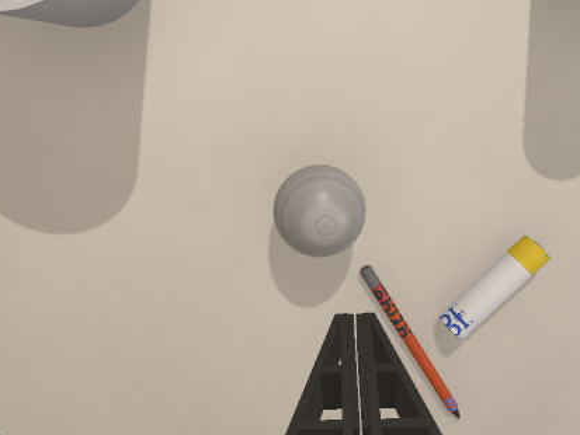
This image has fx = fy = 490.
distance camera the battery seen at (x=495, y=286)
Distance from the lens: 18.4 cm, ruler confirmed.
18.4 cm.
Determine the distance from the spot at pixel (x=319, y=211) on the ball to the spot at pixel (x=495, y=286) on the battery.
8.2 cm.
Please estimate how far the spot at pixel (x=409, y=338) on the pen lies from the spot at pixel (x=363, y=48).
11.3 cm.
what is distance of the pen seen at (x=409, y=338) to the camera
19.6 cm.
